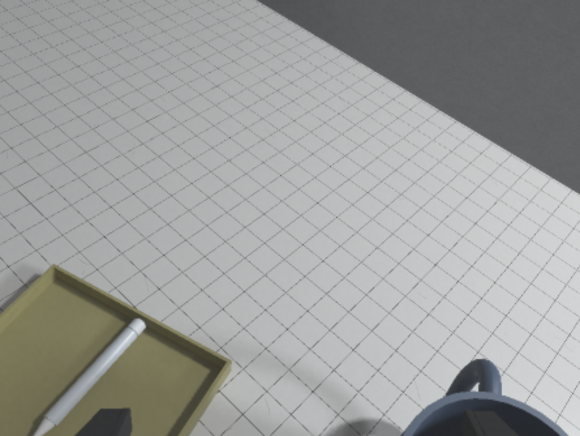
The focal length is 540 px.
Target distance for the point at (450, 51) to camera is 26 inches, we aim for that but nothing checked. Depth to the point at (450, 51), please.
approx. 90.7 inches

